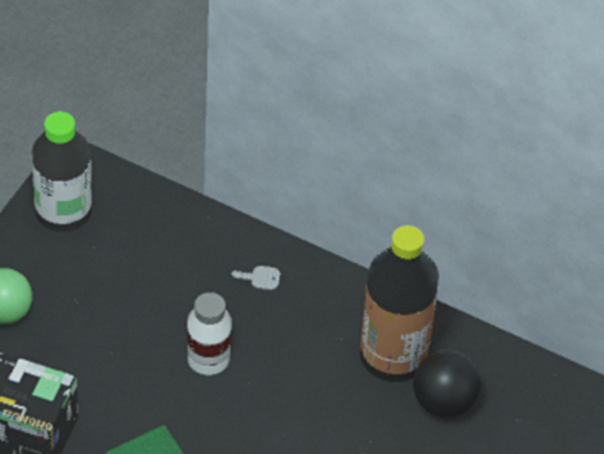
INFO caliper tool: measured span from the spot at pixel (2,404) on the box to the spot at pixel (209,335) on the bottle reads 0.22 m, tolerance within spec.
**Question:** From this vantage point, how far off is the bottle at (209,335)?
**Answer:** 2.71 m from the camera.

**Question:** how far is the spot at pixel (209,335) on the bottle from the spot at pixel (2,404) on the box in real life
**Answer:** Based on your figure, 0.22 m.

